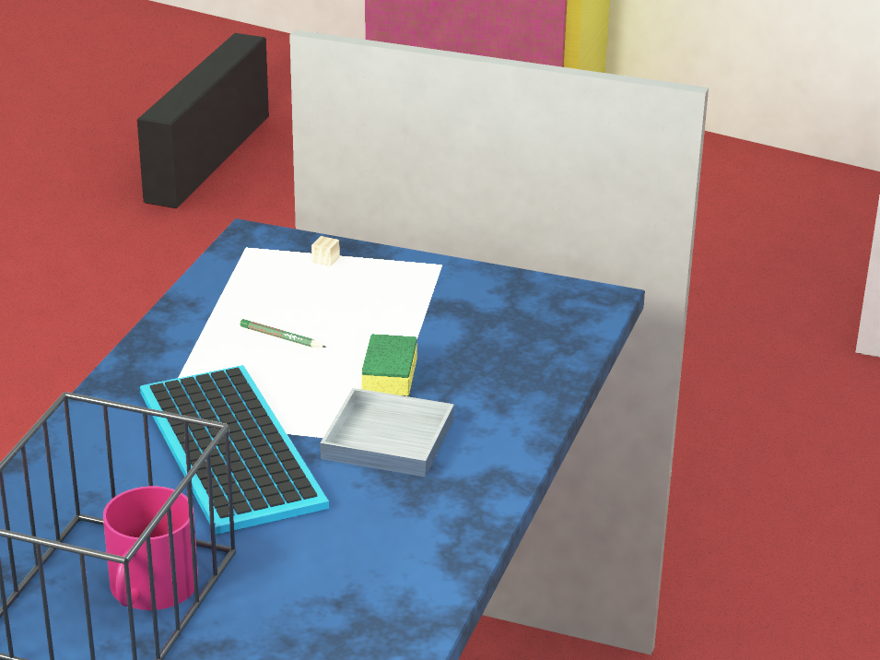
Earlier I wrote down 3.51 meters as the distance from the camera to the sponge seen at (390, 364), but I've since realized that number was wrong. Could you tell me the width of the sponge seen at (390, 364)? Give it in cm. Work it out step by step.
Distance ≈ 231.5 cm
Opposite edges: (365, 359), (414, 367)
Apparent size = √((414 - 365)² + (367 - 359)²) = 50 px
Focal length ≈ 1950 px
Physical size = distance · apparent size / focal length = 231.5 · 50 / 1950 = 5.9 cm
